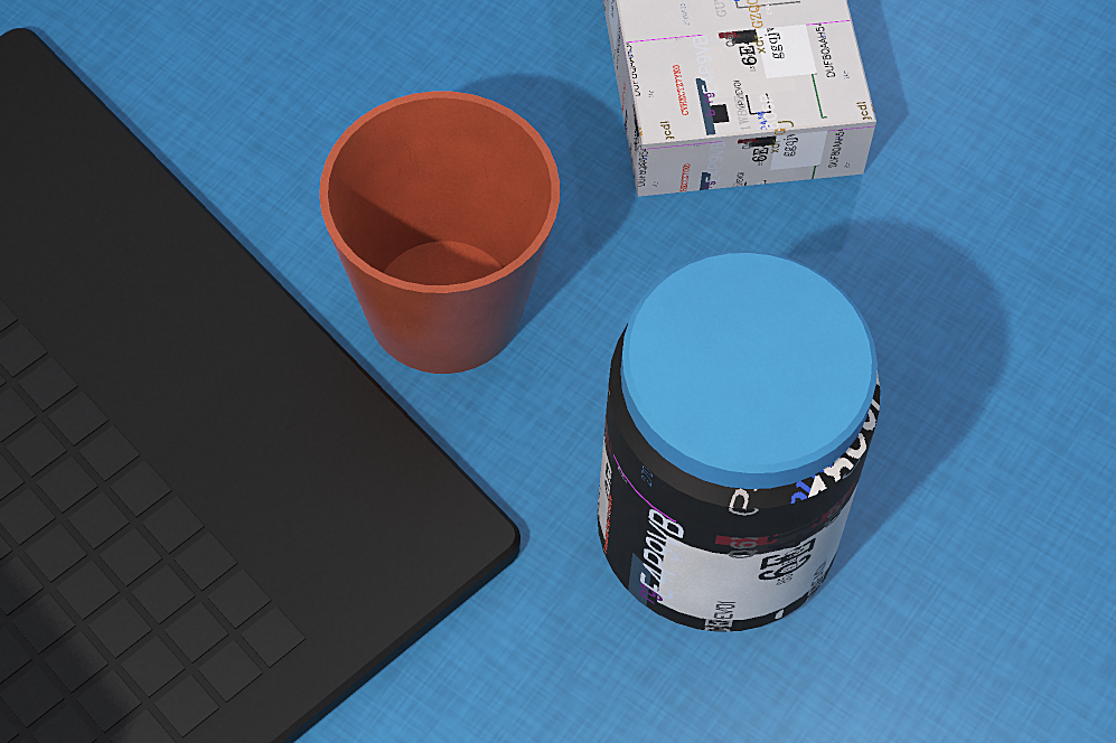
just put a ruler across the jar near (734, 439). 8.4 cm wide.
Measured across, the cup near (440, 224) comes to 8.3 cm.
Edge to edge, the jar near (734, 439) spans 8.4 cm.
